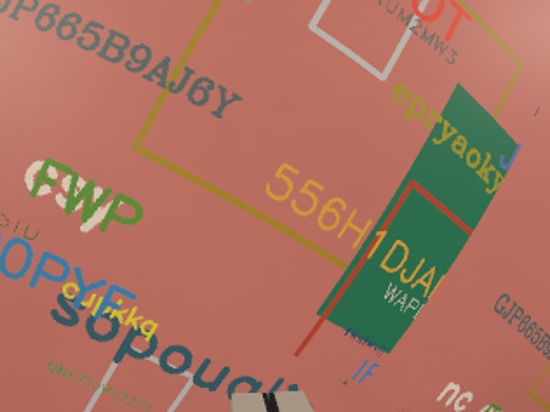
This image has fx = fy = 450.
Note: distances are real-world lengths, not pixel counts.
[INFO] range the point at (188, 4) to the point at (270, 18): 2.6 cm
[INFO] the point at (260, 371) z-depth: 16.3 cm
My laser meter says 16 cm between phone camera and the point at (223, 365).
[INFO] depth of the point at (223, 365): 16 cm
